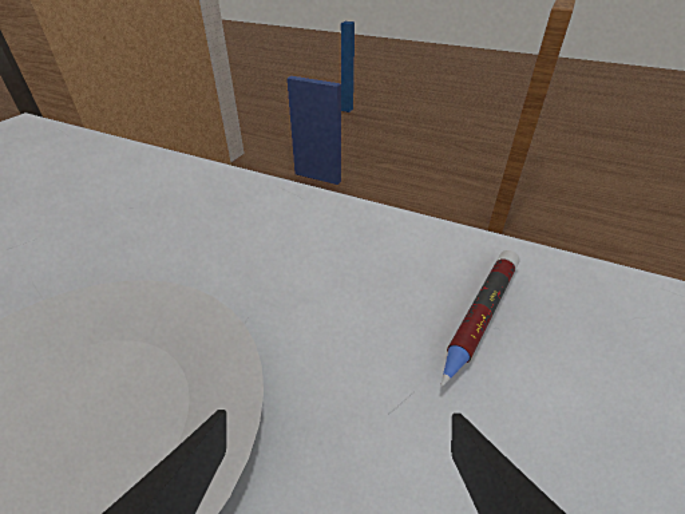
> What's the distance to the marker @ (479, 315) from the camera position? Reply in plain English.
It's about 10.5 in away.
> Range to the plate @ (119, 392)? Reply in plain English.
About 9.3 in.
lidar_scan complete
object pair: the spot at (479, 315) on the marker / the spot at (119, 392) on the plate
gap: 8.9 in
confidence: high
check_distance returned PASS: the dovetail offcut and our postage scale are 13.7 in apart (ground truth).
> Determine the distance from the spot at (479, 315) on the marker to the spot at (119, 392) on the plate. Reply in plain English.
It's 8.9 in, as stated.
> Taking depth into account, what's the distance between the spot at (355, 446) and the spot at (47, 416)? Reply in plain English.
Straight line: 6.7 in.
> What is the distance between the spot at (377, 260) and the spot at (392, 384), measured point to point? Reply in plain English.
4.5 in
